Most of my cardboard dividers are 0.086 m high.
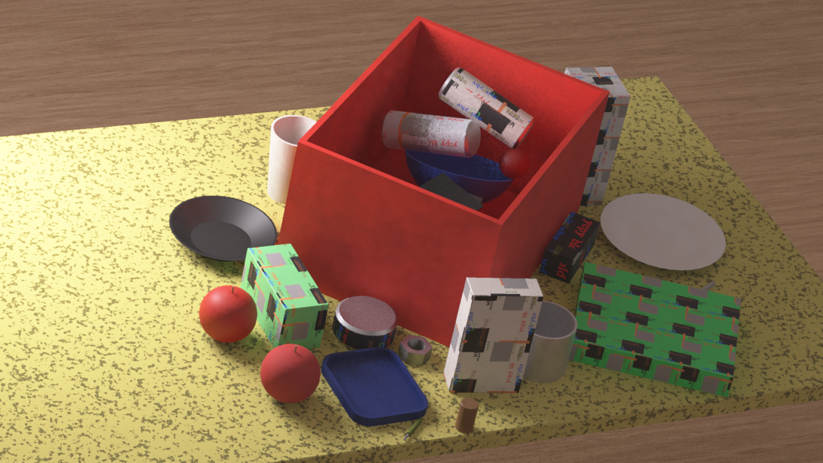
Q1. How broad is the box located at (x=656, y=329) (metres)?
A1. 0.23

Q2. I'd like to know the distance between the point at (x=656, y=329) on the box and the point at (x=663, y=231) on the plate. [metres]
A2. 0.28

